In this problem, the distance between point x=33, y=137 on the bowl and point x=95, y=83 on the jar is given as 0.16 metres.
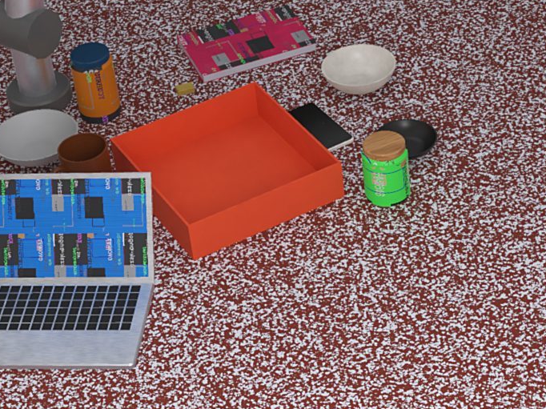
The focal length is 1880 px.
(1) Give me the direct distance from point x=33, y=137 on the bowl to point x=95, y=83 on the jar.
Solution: 0.16 metres
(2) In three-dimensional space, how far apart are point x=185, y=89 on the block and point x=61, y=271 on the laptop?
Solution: 0.57 metres
